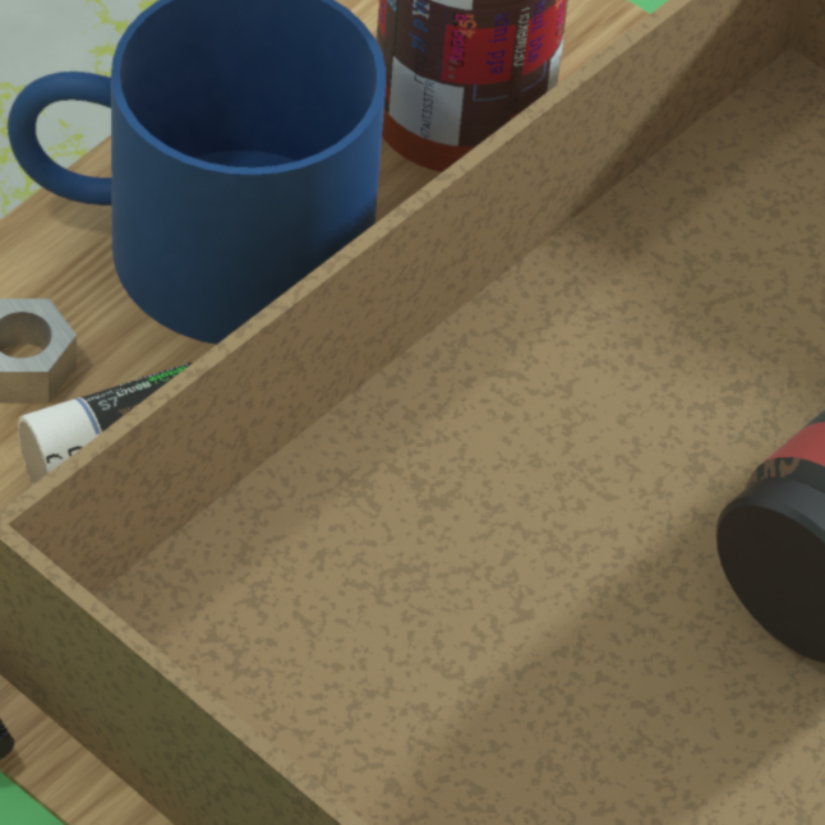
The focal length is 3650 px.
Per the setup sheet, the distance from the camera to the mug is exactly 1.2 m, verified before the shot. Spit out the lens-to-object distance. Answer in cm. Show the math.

Distance = 120.0 cm (your figure)
So the depth is 120.0 cm.
